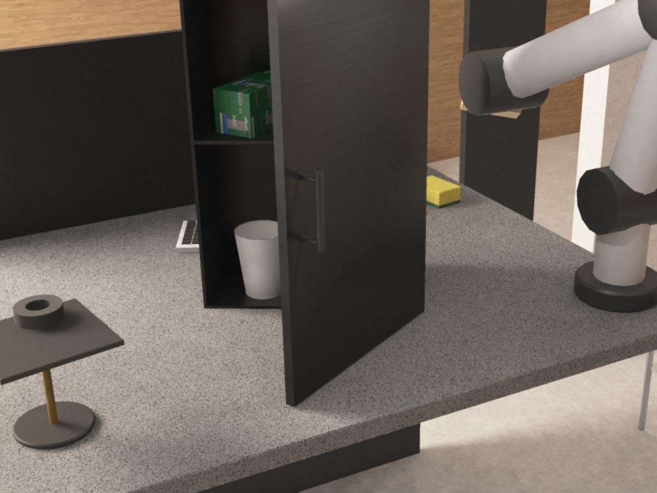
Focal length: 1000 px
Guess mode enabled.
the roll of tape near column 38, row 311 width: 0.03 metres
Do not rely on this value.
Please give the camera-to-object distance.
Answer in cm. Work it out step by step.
Real size ≈ 6.1 cm
Opposite edges: (13, 316), (62, 307)
Apparent size = √((62 − 13)² + (316 − 307)²) = 50 px
Depth = focal length × real size / apparent size = 1000 × 6.1 / 50 = 122.0 cm
